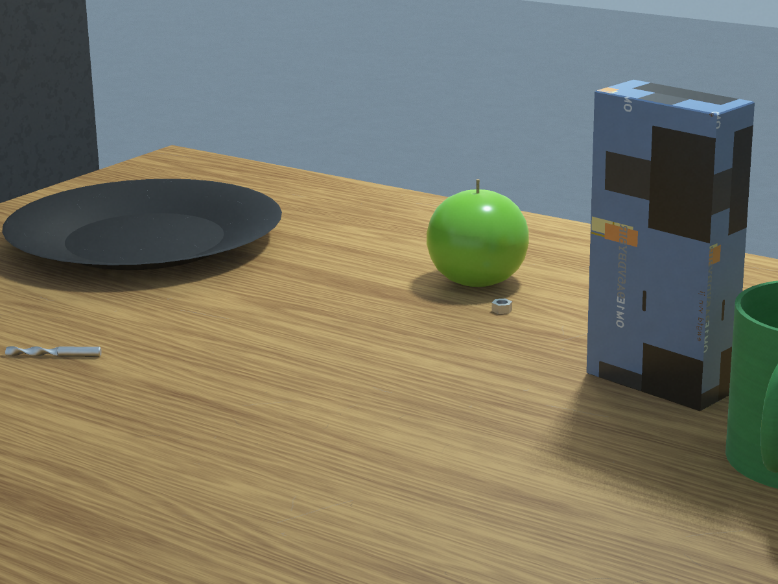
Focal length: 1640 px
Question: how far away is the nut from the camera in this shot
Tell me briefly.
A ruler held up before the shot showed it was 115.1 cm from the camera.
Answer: That's 115.1 cm.

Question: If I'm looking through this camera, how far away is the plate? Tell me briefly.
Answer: That's 134.8 cm.

